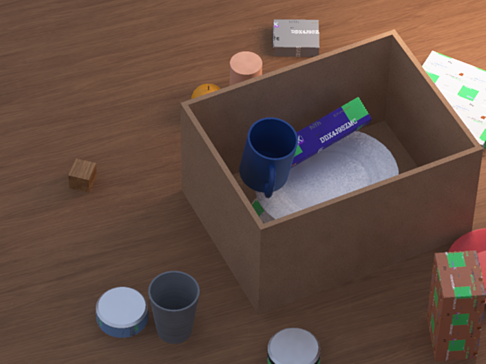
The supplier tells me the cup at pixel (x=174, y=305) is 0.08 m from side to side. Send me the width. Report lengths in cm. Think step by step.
Real span ≈ 8.0 cm (given)
Answer: 8.0 cm
